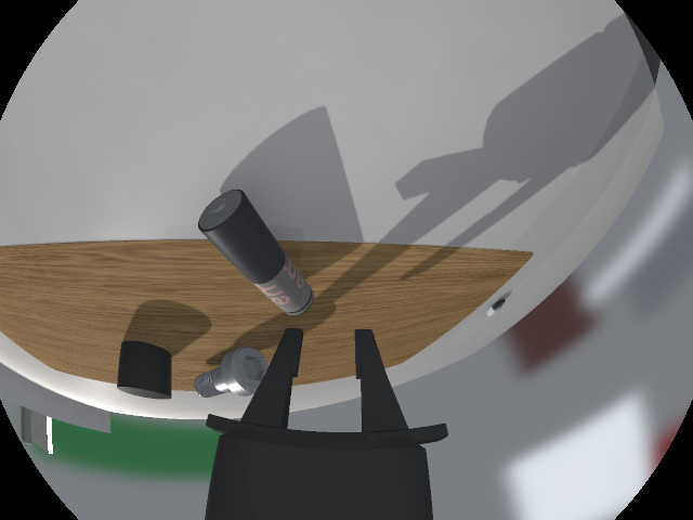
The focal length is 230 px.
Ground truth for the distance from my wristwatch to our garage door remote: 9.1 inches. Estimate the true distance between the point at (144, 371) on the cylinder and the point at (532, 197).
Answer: about 9.4 inches
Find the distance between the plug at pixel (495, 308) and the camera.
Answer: about 8.6 inches
